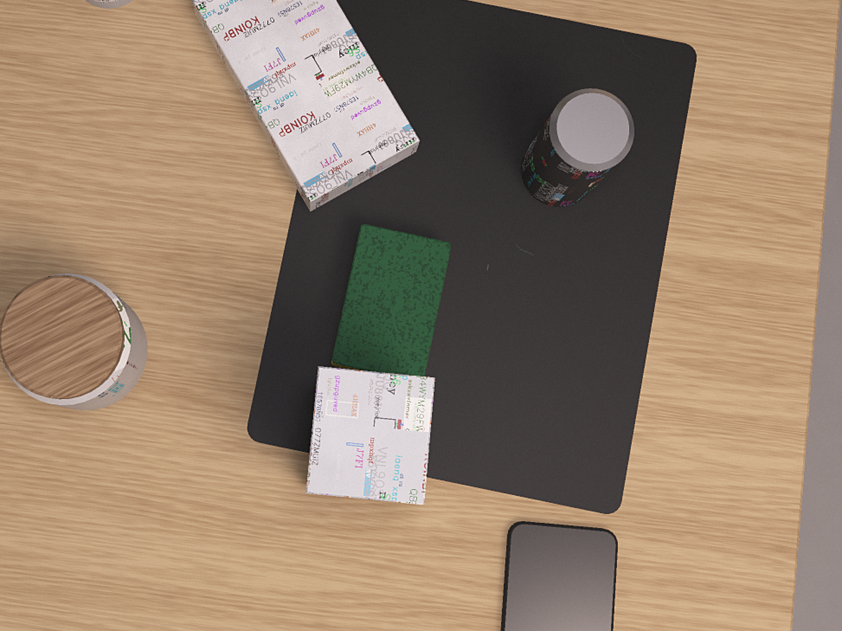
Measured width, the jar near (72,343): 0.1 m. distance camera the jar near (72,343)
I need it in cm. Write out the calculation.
Actual span ≈ 10.0 cm (your figure)
Endpoints: (44, 400), (102, 284)
Apparent span = sqrt((102 - 44)^2 + (400 - 284)^2) = 130 px
Focal length ≈ 1450 px
Depth = focal length * actual span / apparent span = 1450 * 10.0 / 130 = 111.5 cm
